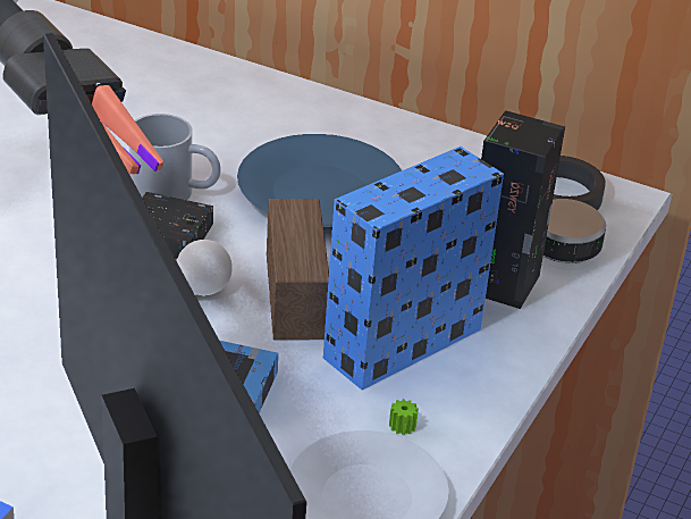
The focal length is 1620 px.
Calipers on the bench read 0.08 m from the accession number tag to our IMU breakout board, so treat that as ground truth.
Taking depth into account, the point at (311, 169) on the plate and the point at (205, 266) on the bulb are 0.29 m apart.
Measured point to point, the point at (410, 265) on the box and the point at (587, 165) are 0.45 m apart.
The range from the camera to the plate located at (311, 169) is 1.93 m.
